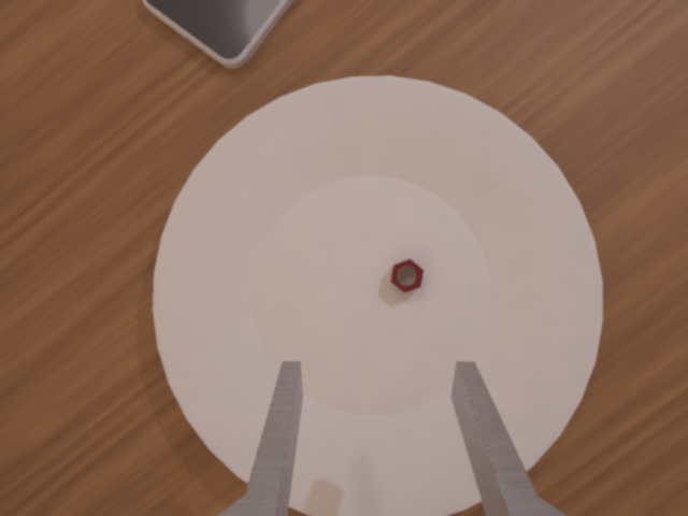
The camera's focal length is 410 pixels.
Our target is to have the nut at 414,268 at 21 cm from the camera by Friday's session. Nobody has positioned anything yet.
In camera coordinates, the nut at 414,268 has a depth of 21.5 cm.
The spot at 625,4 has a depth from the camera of 22.5 cm.
